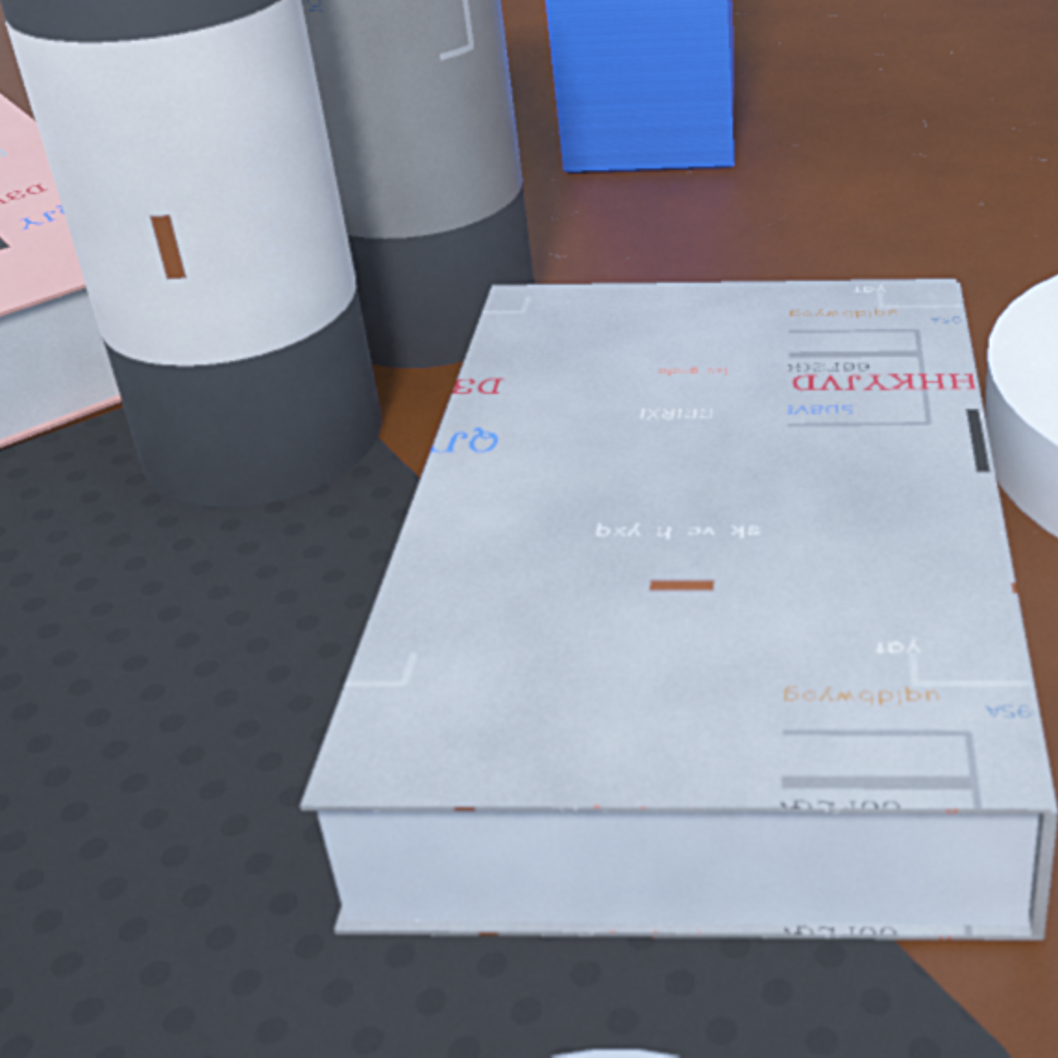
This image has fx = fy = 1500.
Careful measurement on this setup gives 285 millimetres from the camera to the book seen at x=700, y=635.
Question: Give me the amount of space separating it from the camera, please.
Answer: 285 millimetres

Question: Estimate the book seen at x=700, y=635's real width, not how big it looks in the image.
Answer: 126 millimetres

